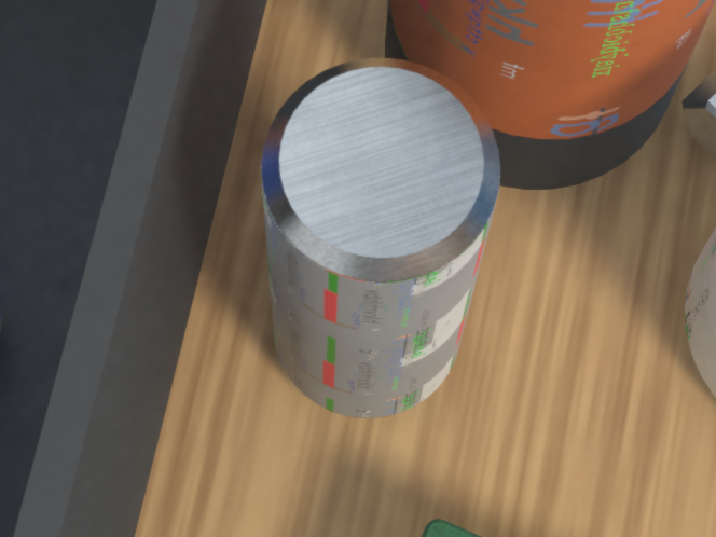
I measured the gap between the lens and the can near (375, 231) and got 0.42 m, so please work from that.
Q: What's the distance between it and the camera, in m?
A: 0.42 m
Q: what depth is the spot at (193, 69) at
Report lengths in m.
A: 0.465 m
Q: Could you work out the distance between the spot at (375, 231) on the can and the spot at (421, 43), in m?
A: 0.109 m
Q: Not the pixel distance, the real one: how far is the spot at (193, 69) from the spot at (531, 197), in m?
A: 0.137 m
